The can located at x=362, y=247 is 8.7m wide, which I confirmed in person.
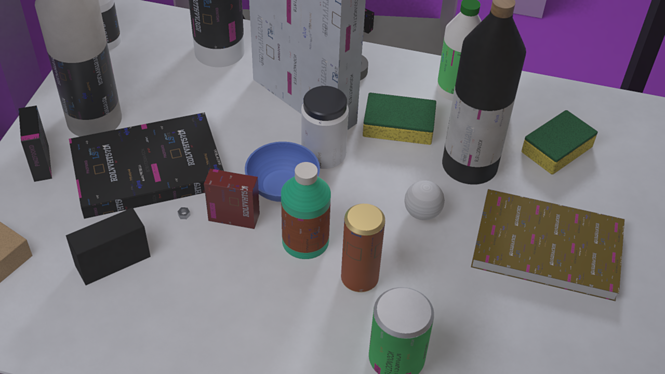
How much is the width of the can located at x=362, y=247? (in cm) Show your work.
8.7m can't be right, so I'll go by the picture.
Distance ≈ 116.4 cm
Opposite edges: (343, 245), (381, 250)
Span in the image = √((381 - 343)² + (250 - 245)²) = 38 px
Focal length ≈ 890 px
Actual span = distance · span in the image / focal length = 116.4 · 38 / 890 = 5.0 cm
